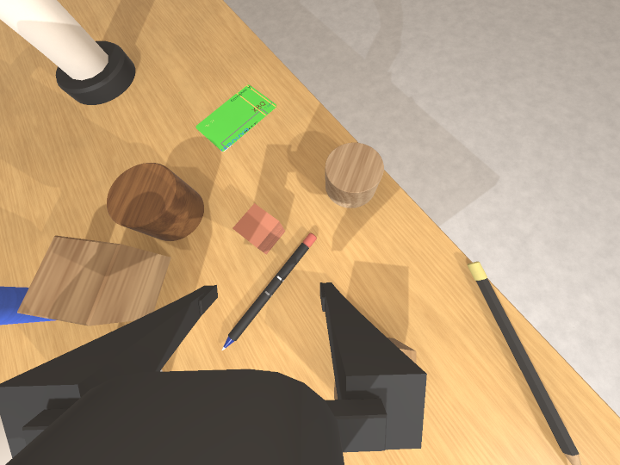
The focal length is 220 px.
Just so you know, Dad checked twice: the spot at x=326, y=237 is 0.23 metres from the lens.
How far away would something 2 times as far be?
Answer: 0.46 metres
